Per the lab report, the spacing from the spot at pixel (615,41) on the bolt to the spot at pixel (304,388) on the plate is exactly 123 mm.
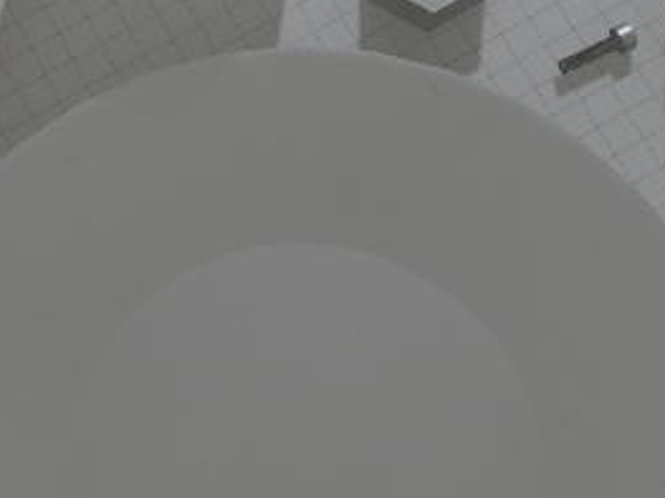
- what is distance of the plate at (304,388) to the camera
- 257 mm
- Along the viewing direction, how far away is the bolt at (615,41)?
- 264 mm
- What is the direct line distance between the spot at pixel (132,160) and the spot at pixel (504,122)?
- 94 mm
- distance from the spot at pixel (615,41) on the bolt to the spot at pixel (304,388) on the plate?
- 123 mm
